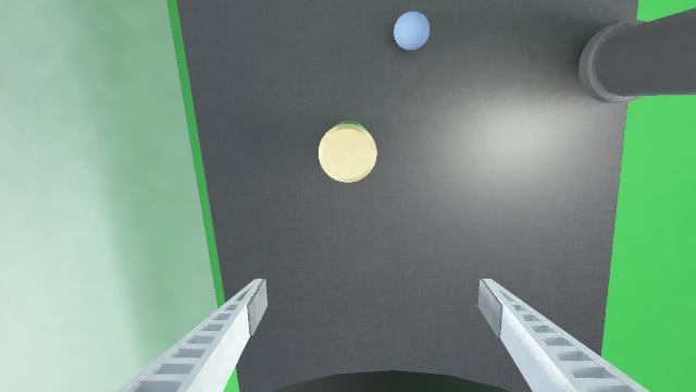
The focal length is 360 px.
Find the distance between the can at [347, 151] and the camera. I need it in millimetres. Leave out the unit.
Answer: 321
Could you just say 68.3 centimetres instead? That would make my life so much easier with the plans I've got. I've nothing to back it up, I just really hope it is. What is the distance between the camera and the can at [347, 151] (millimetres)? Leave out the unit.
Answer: 321
